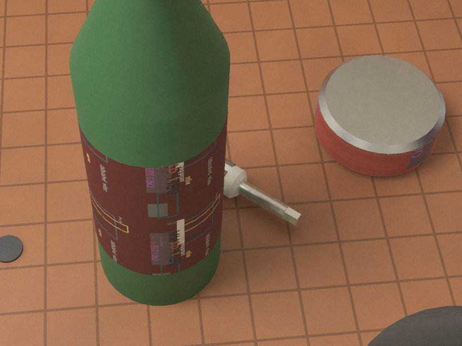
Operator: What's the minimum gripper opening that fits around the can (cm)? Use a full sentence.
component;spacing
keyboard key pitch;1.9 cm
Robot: The span of the can from edge to edge is 8.2 cm.
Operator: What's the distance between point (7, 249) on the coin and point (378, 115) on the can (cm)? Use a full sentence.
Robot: The distance from point (7, 249) on the coin to point (378, 115) on the can is 25.6 cm.
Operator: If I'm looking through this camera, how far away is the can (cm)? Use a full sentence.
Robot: The depth of the can is 60.3 cm.
